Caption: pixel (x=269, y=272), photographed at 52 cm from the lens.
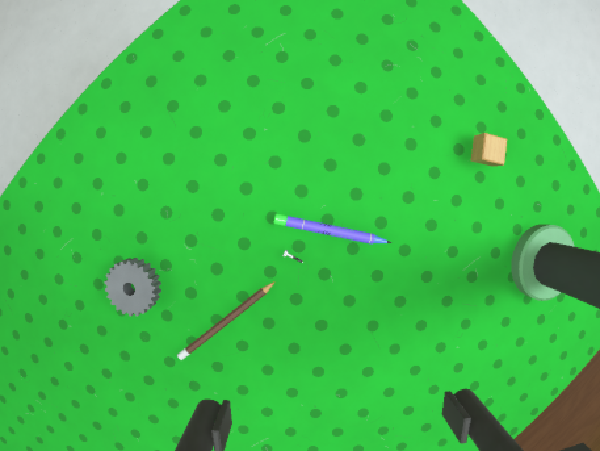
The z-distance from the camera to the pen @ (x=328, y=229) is 50.3 cm.
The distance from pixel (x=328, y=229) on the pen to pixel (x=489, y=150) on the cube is 24.7 cm.
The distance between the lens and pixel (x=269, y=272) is 52 cm.
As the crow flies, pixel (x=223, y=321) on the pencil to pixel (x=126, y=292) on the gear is 14.3 cm.
